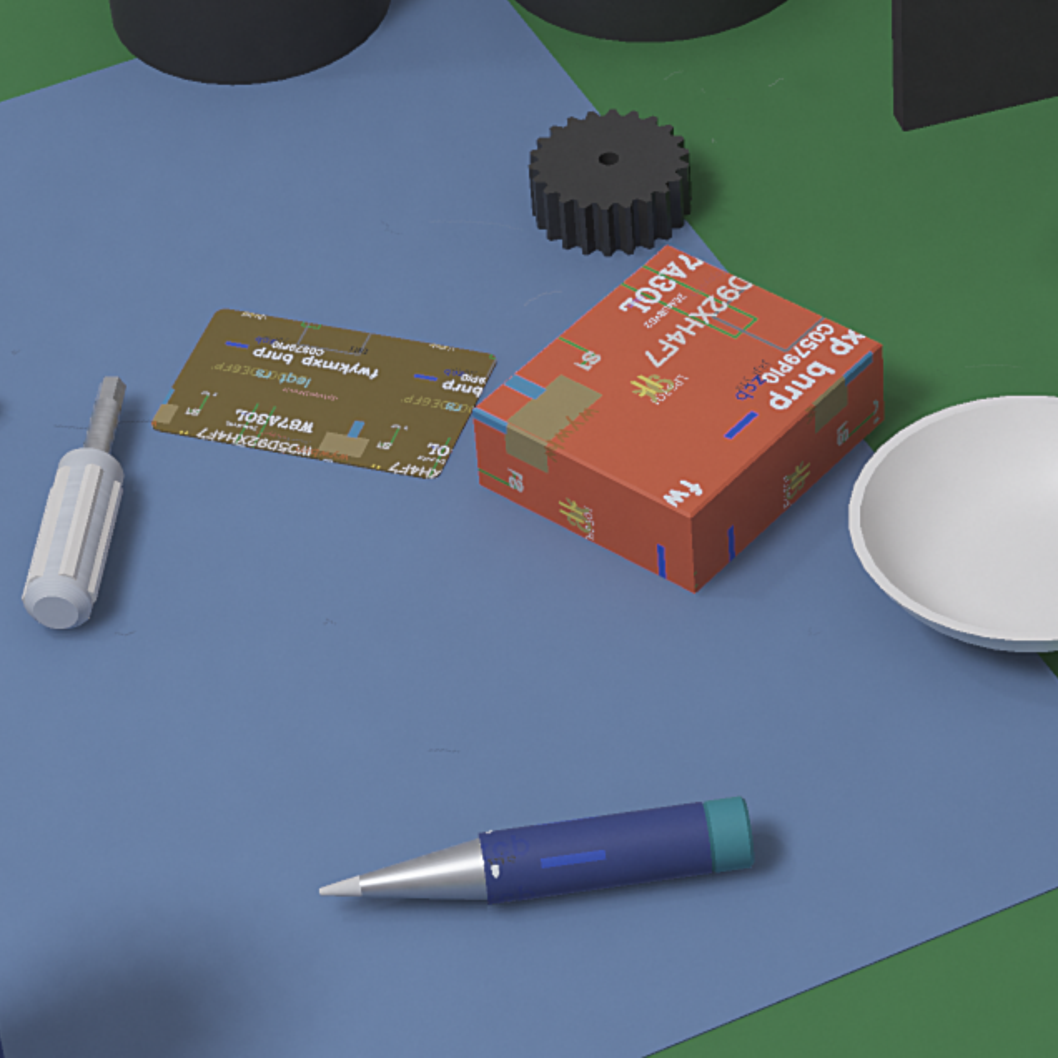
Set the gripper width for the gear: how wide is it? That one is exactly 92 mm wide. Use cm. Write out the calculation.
True size = 9.2 cm (your figure)
There's nothing to calculate: the width is 9.2 cm.
